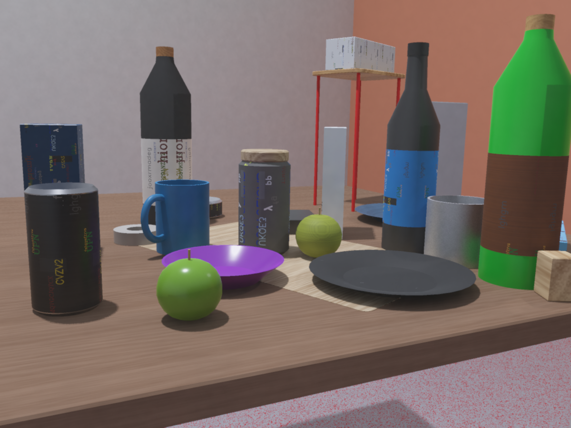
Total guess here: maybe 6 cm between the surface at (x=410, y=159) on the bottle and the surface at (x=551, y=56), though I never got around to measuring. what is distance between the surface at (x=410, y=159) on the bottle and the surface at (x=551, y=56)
22.3 cm.
